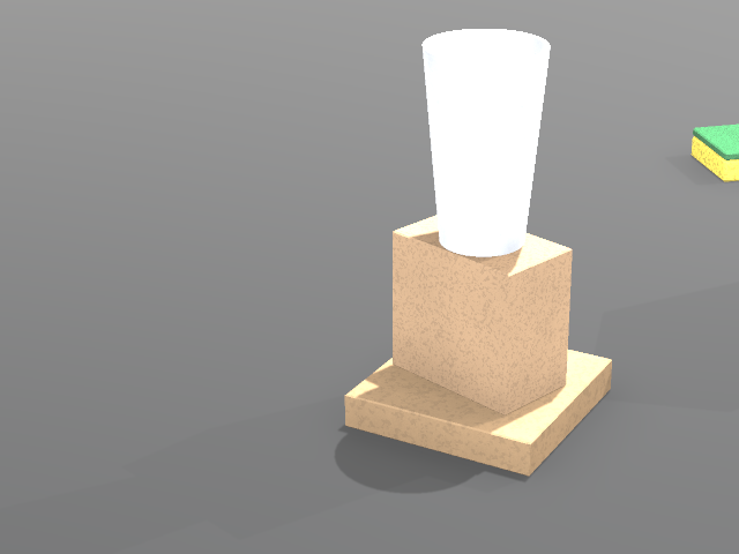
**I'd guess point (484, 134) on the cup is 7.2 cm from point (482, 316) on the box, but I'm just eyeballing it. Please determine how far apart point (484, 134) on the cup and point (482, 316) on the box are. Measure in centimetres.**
10.1

